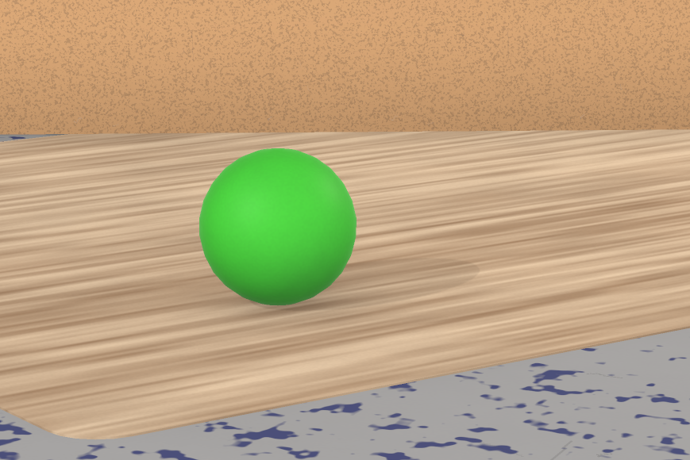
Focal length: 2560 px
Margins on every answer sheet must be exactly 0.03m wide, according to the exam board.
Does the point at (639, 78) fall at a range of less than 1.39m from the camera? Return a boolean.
true

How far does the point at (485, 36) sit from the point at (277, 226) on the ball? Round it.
roughly 0.28m

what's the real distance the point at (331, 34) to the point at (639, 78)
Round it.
roughly 0.11m

